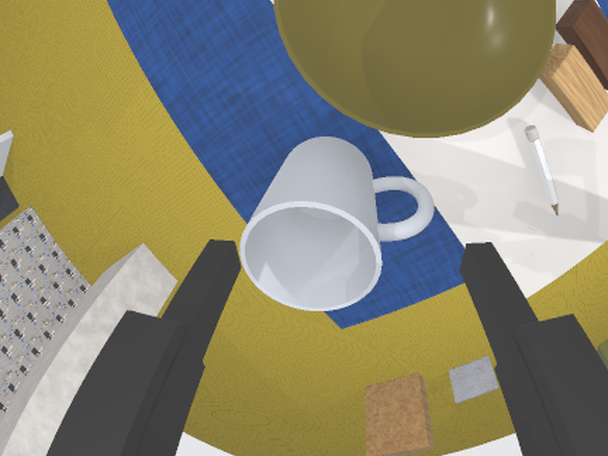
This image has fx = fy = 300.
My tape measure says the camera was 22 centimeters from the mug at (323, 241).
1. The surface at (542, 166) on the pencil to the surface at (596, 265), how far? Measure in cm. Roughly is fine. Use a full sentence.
From the surface at (542, 166) on the pencil to the surface at (596, 265) it is 147 centimeters.
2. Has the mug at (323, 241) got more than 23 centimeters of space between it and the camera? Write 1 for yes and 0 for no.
0
